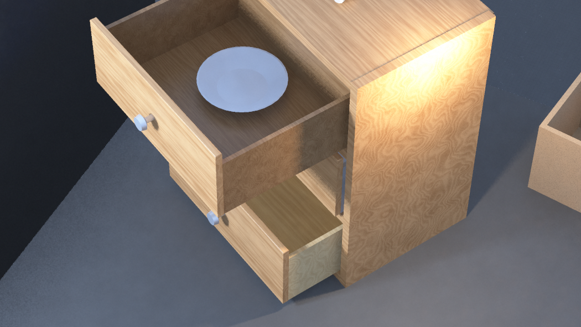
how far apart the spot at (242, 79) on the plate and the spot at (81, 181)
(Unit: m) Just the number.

0.5

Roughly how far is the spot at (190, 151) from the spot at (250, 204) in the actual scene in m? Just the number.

0.5

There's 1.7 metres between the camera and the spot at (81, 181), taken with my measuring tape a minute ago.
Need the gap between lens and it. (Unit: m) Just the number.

1.7

